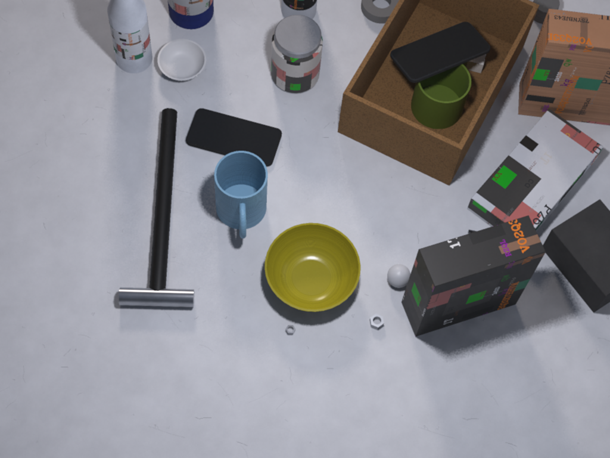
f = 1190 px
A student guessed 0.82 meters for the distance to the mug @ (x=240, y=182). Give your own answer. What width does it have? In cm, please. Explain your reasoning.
Distance ≈ 176.4 cm
Edges: (215, 194), (266, 194)
Size in the image = 266 - 215 = 51 px
True size = distance * size in the image / focal length = 176.4 * 51 / 1190 = 7.6 cm
